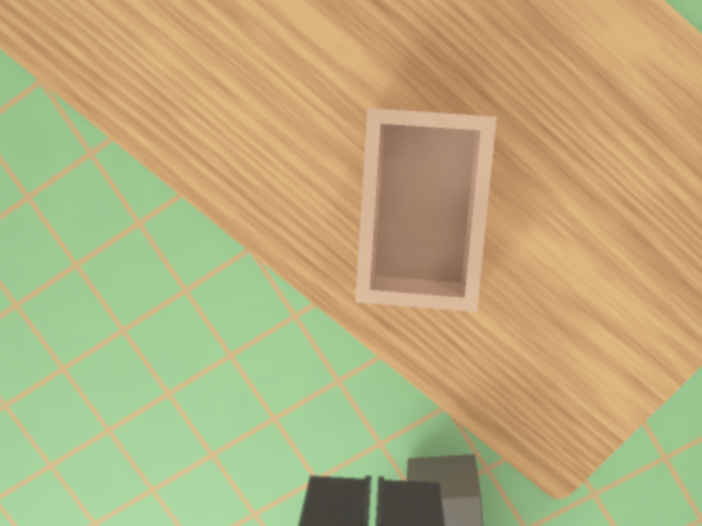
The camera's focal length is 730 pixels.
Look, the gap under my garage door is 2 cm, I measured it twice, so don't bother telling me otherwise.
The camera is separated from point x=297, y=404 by 46.1 cm.
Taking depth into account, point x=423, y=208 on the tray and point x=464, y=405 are 12.6 cm apart.
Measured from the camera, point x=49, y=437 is 48.4 cm away.
